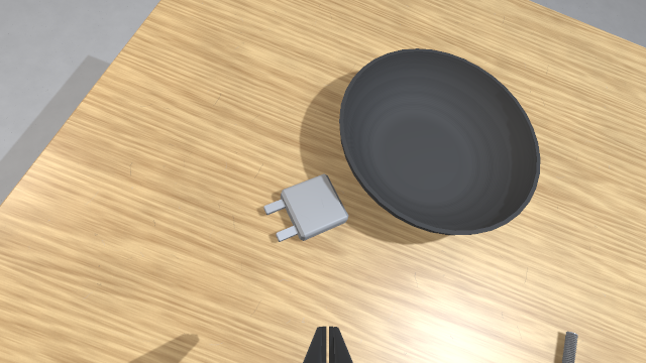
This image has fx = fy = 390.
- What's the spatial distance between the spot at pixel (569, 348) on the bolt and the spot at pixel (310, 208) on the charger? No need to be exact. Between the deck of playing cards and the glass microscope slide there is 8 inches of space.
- Roughly 8 inches.
